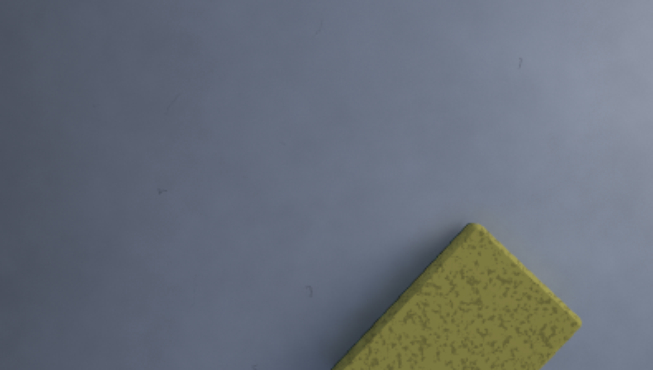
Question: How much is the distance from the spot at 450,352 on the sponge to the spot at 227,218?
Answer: About 0.117m apart.

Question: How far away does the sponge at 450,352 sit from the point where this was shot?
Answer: Roughly 0.252m.

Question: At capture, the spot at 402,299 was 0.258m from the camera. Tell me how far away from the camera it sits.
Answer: No need to estimate: it's 0.258m.

